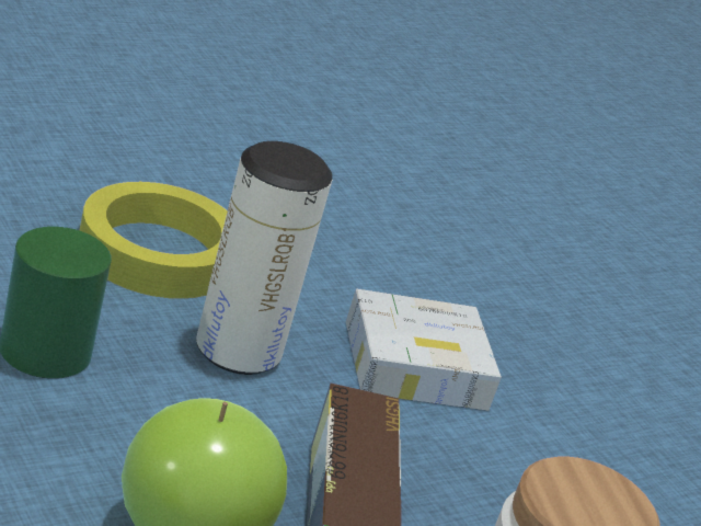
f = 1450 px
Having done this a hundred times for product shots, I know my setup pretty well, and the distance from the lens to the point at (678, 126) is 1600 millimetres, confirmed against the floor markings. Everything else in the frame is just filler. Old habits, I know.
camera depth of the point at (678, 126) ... 1600 millimetres
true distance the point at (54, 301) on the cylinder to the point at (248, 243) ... 128 millimetres
